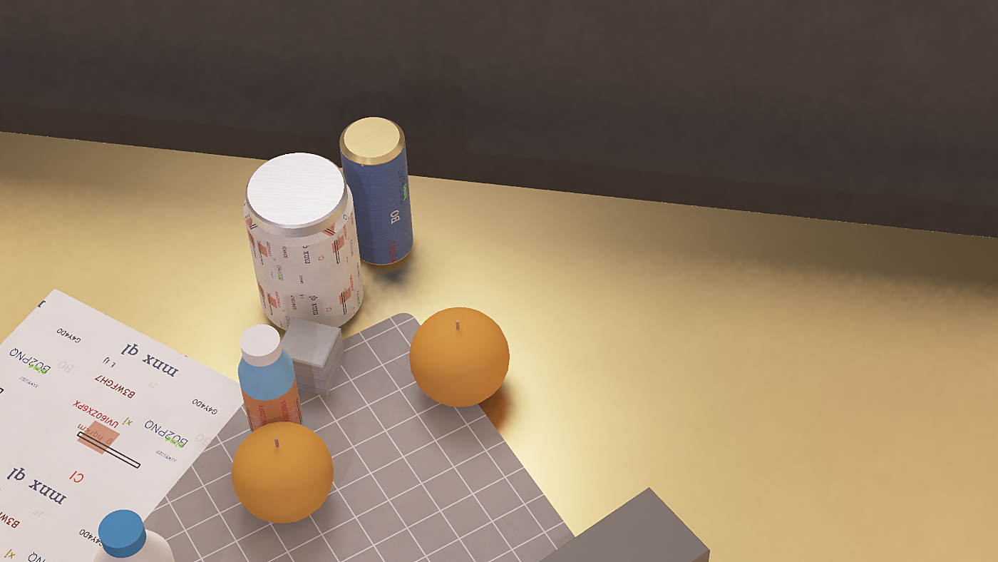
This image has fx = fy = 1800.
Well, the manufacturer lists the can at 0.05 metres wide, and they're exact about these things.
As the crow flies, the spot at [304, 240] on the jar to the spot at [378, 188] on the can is 0.1 metres.
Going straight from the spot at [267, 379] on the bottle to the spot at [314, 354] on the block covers 0.09 metres.
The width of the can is 0.05 metres.
